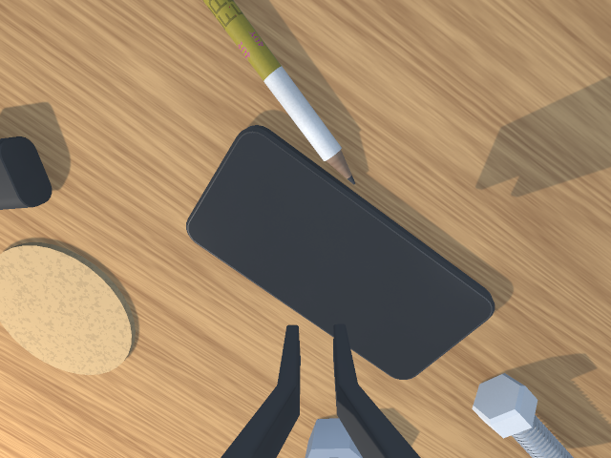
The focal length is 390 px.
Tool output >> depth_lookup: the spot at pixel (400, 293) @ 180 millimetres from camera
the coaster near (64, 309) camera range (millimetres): 231
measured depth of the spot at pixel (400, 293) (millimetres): 180
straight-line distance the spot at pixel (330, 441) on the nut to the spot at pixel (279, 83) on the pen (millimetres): 190
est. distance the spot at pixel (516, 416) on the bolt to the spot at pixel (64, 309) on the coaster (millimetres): 247
